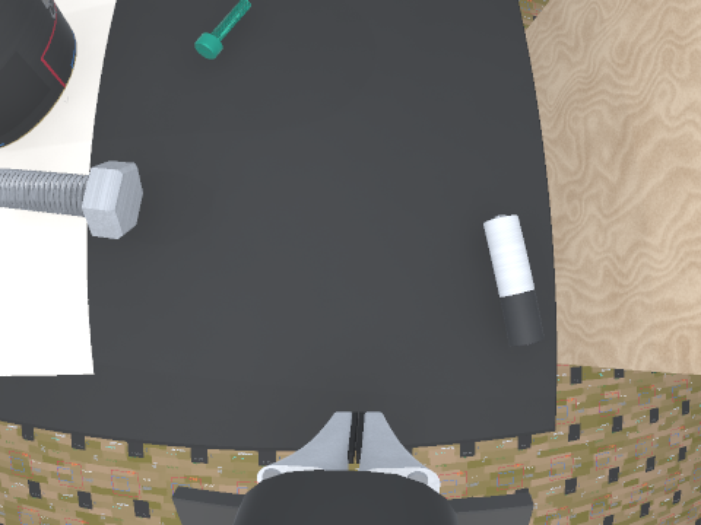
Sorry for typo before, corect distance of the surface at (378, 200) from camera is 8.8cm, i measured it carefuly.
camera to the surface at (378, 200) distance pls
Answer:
8.8cm.
